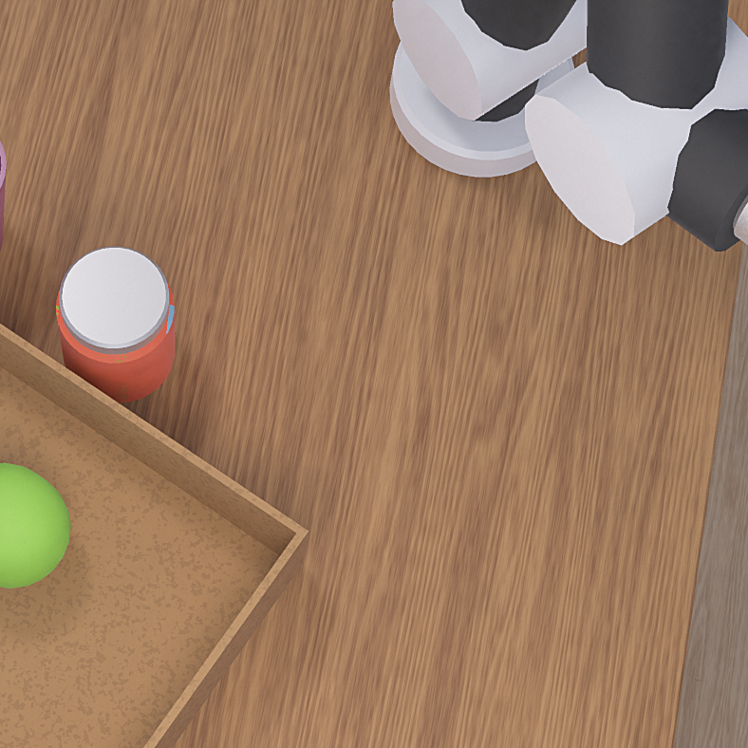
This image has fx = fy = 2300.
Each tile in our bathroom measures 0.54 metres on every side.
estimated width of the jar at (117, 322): 0.07 metres
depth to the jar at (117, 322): 1.37 metres
